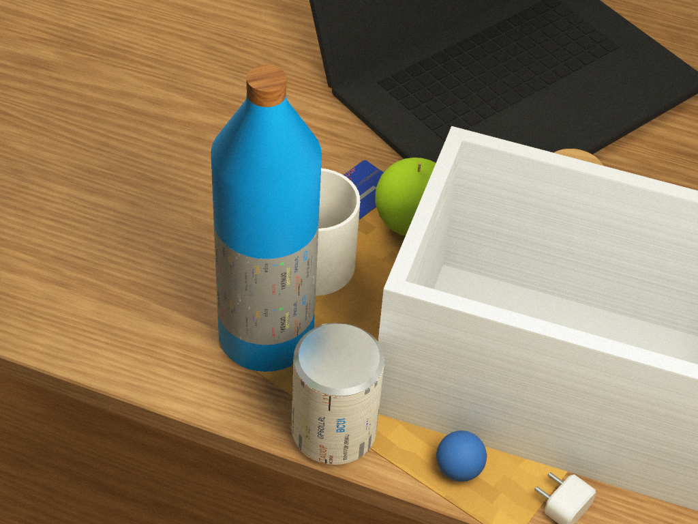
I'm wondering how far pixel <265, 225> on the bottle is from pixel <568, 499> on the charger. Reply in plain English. Straight-line distance, pixel <568, 499> on the charger to pixel <265, 225> on the bottle: 0.337 m.
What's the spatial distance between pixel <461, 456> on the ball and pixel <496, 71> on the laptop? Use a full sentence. The Euclidean distance from pixel <461, 456> on the ball to pixel <496, 71> on the laptop measures 0.523 m.
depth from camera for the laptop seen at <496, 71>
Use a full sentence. The range from the camera to the laptop seen at <496, 71> is 1.47 m.
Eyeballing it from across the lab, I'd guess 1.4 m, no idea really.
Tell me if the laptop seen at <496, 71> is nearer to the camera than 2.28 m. yes
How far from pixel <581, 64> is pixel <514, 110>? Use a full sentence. The direct distance between pixel <514, 110> and pixel <581, 64> works out to 0.112 m.
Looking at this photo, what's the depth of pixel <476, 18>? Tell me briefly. The distance from the camera to pixel <476, 18> is 1.53 m.
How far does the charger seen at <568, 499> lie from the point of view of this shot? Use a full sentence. The z-distance from the camera to the charger seen at <568, 499> is 1.101 m.
